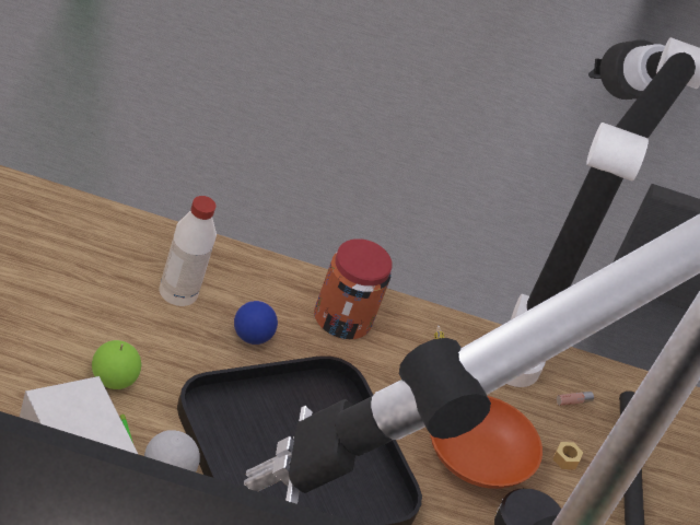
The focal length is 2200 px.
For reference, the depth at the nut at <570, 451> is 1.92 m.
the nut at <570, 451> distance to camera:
1.92 m
